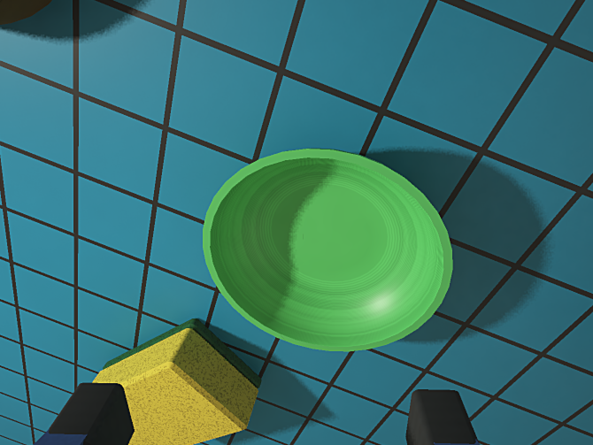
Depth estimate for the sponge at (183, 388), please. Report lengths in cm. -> about 19.9 centimetres
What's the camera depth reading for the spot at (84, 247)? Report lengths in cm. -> about 20.5 centimetres
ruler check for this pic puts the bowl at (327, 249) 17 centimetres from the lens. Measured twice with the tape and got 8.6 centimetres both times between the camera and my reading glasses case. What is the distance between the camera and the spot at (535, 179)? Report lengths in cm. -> about 14 centimetres
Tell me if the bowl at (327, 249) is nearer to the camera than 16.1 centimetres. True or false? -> false
